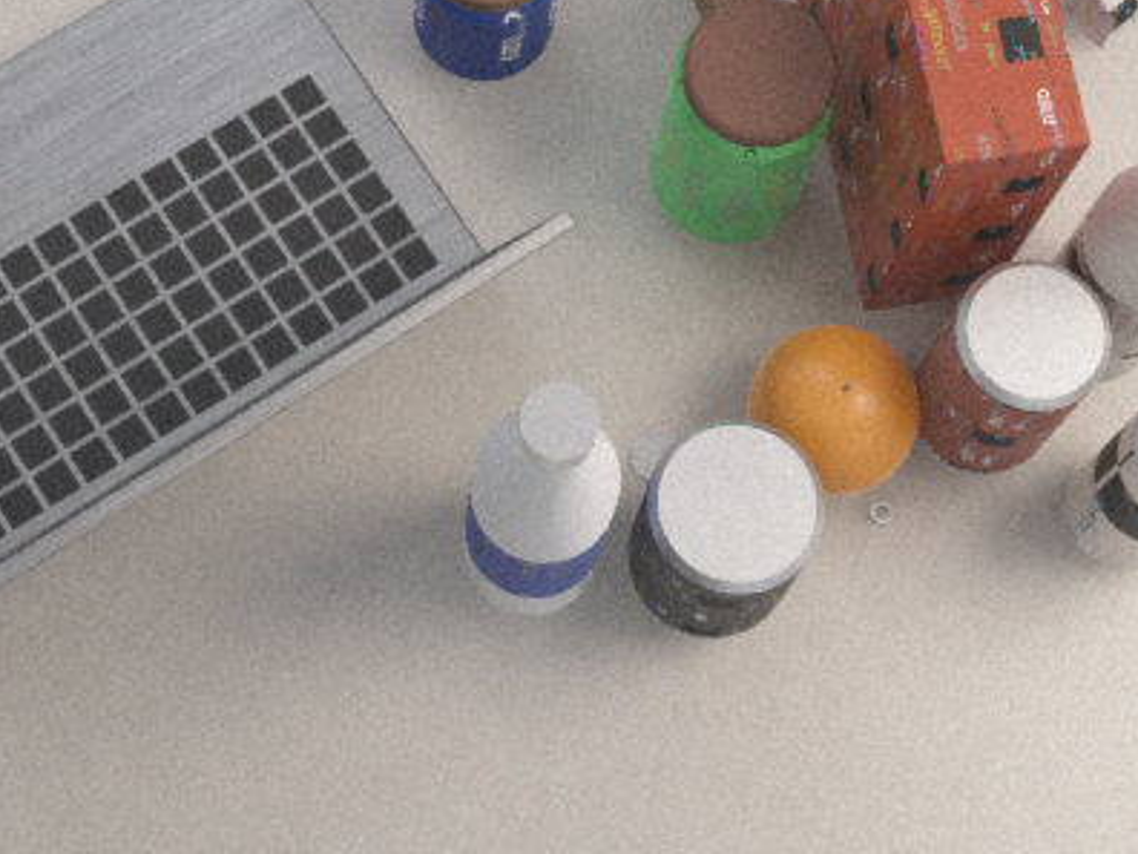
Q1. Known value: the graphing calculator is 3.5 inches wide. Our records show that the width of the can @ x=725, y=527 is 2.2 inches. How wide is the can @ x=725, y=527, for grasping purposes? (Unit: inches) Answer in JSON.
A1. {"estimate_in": 2.2}

